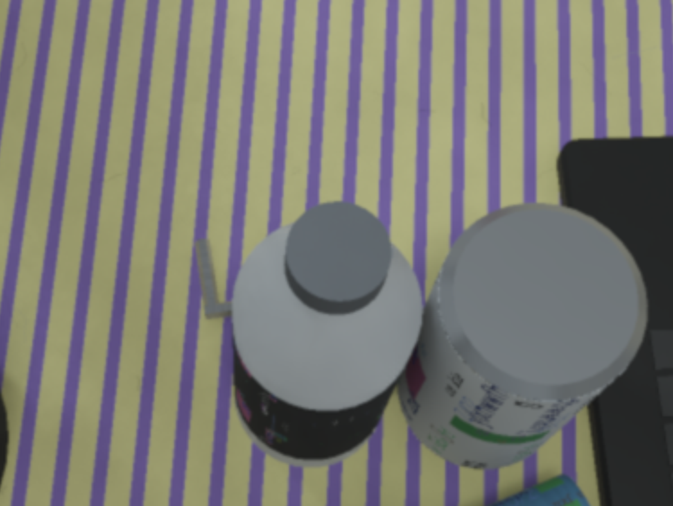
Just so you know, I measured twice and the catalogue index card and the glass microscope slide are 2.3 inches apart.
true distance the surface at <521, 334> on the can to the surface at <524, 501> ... 4 inches.
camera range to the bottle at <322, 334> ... 14.9 inches.
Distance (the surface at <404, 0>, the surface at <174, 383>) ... 8 inches.
